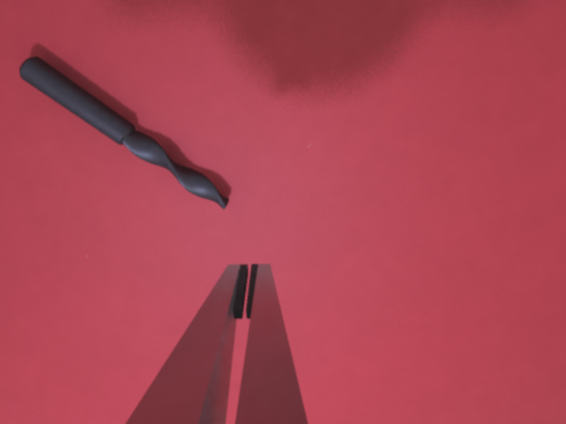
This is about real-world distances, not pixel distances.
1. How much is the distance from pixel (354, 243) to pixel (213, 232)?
Estimated: 86 millimetres.
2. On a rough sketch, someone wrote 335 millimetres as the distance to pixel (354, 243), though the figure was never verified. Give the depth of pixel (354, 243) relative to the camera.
That's 184 millimetres.
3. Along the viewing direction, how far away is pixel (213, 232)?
Maybe 179 millimetres.
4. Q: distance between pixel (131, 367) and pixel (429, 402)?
approx 269 millimetres
